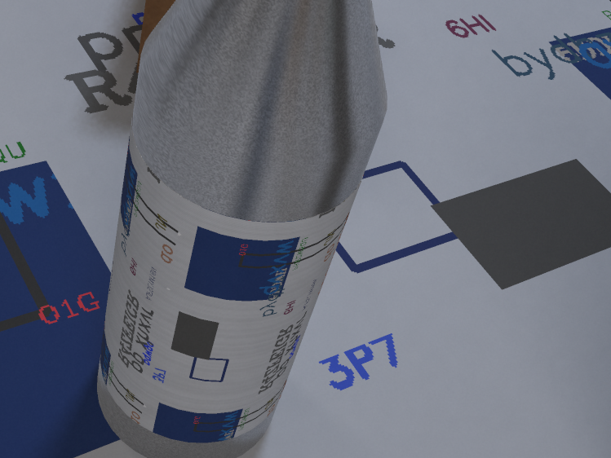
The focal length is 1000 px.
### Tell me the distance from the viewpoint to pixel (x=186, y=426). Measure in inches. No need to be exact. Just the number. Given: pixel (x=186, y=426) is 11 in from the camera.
11

